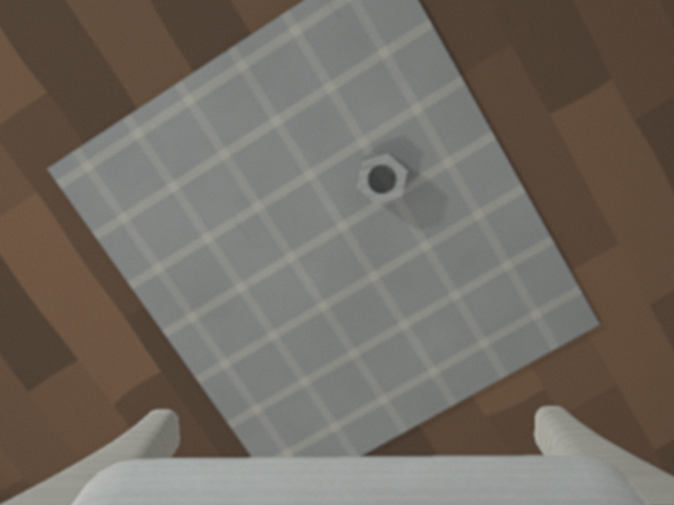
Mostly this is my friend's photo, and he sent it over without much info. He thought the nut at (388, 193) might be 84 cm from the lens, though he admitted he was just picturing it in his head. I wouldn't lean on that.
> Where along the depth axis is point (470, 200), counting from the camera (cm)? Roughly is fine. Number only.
40
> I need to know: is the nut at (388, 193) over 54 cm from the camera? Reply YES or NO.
NO.
